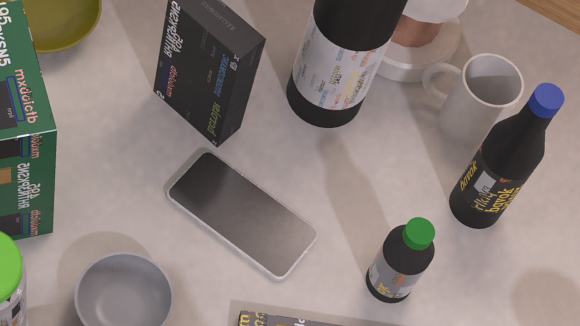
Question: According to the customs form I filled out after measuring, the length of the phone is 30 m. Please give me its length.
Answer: I think there's been a mix-up: it looks like 0.16 m, not 30 m.

